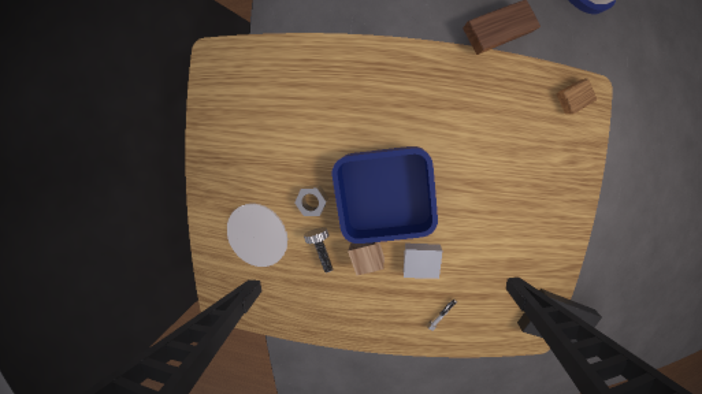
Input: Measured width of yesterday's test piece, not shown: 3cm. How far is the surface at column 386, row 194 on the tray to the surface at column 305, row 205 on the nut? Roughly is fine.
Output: 9cm
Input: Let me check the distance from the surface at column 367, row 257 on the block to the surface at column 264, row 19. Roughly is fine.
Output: 30cm
